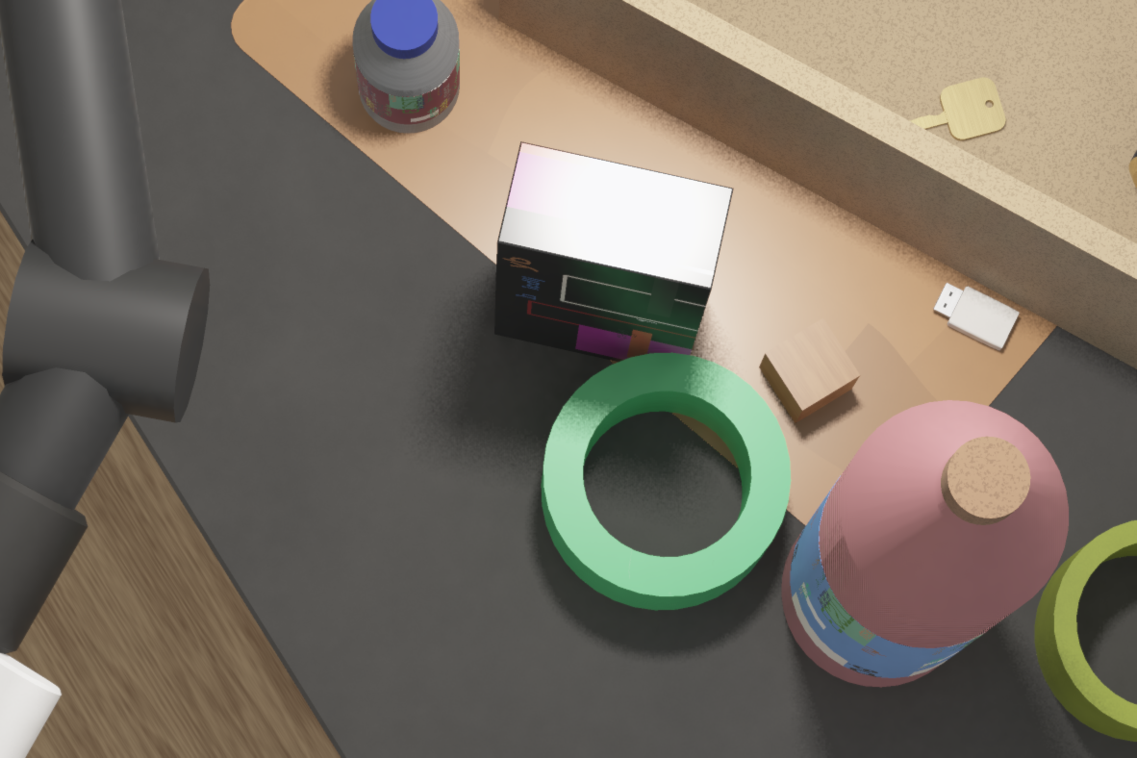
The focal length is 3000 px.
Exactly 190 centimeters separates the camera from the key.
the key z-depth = 190 centimeters
